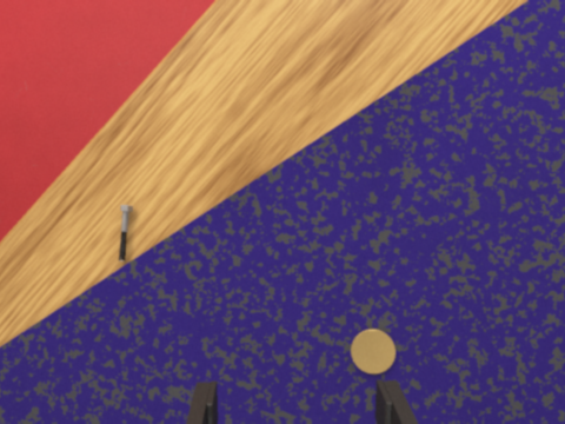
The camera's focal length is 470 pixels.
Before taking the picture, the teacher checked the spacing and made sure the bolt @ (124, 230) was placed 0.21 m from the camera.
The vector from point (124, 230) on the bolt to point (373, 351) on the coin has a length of 0.12 m.
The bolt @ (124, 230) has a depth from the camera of 0.21 m.
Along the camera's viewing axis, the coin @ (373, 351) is 0.21 m out.
